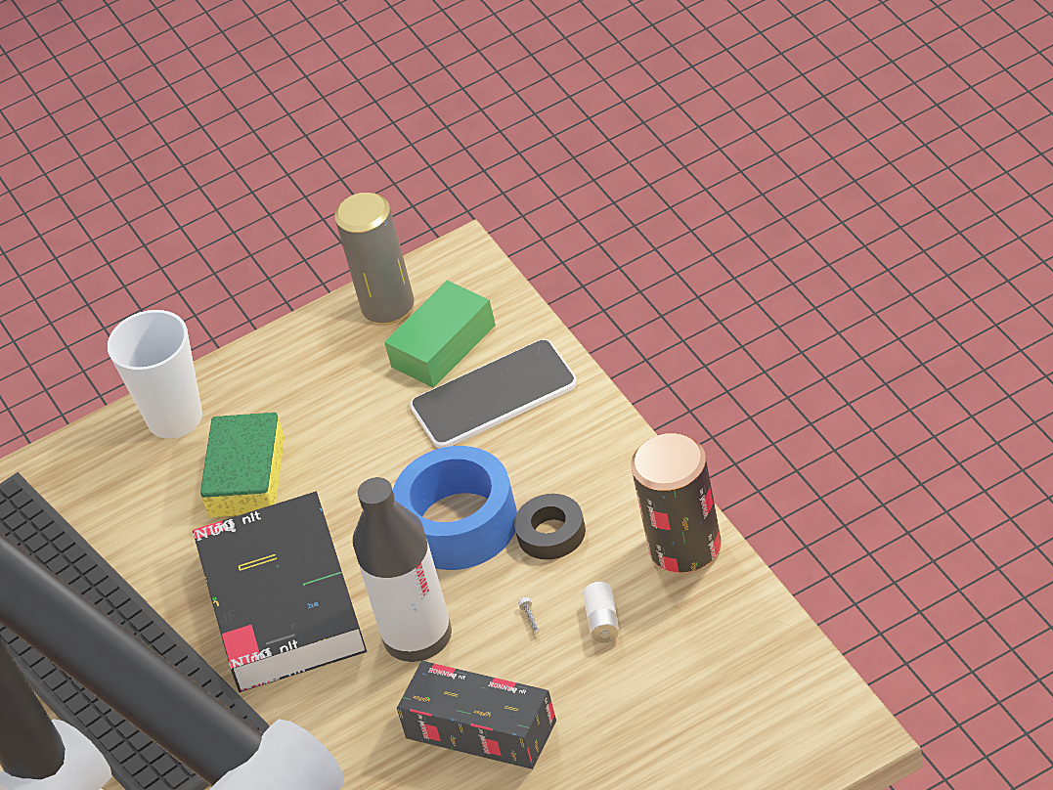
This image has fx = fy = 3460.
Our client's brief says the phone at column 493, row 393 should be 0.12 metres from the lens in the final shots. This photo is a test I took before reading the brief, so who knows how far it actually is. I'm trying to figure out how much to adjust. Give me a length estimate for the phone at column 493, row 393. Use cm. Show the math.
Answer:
Distance from the camera ≈ 327.3 cm
Opposite edges: (422, 426), (563, 361)
Apparent size = √((563 - 422)² + (426 - 361)²) = 155 px
Real size = distance from the camera · apparent size / focal length = 327.3 · 155 / 3460 = 14.7 cm
